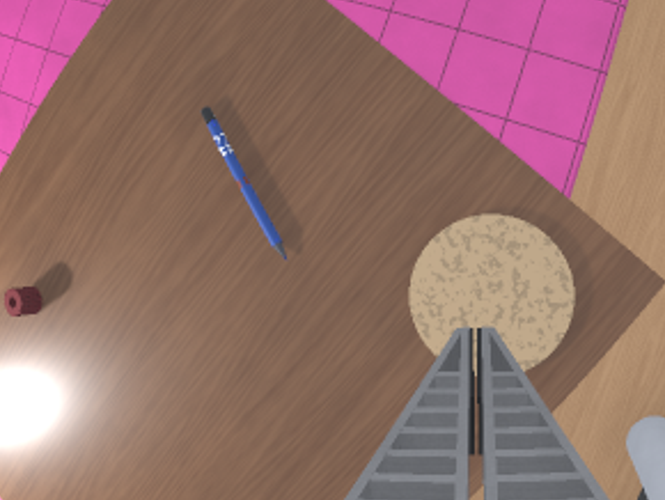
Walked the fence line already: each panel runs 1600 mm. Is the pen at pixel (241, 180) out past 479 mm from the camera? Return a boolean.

false

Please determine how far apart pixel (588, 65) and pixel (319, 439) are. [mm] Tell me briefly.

A string stretched from pixel (588, 65) to pixel (319, 439) would measure 279 mm.

